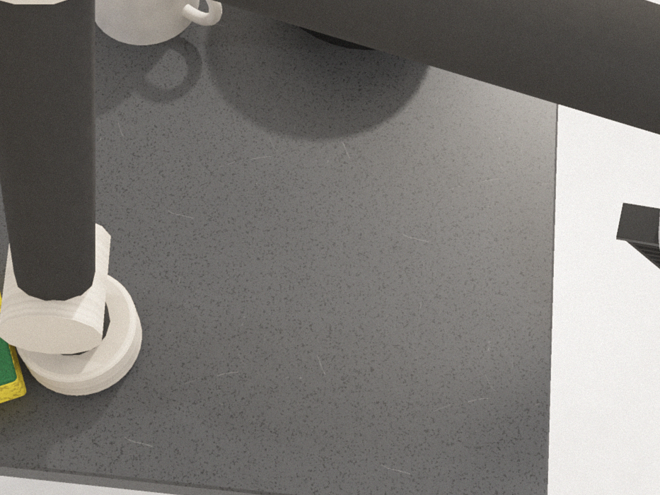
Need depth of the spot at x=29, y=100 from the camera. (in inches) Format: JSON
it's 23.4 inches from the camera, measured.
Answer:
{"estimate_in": 23.4}
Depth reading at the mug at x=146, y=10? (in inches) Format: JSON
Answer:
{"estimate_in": 41.2}
